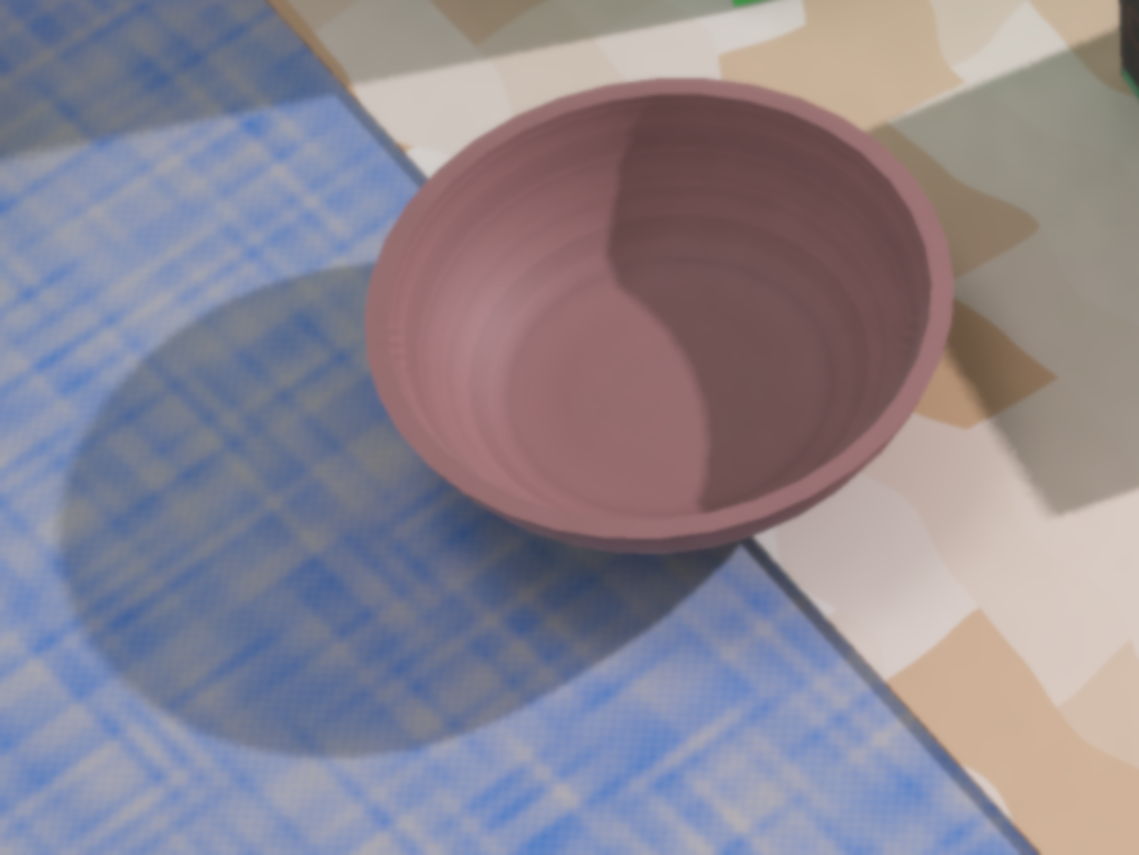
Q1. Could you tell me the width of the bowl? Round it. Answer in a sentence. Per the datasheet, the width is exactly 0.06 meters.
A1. No need to estimate: it's 0.06 meters.

